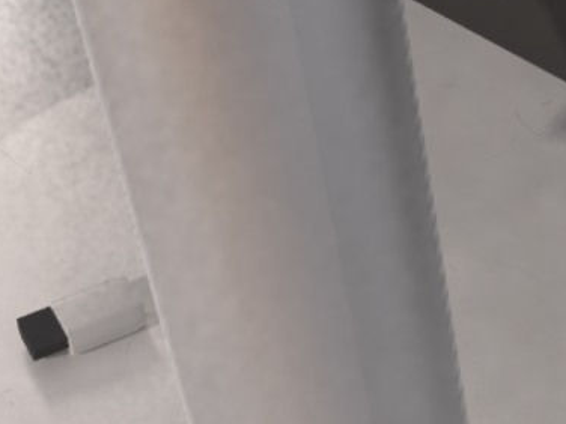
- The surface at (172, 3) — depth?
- ~30.3 cm.
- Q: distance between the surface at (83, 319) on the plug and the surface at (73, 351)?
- ~1.6 cm.
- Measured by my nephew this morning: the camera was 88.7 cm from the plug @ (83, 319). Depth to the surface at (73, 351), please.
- ~88.6 cm.
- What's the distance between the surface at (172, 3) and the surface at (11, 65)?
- ~74 cm.
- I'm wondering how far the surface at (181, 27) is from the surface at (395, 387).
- ~9.2 cm.
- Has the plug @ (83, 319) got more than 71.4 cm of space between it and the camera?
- Yes.
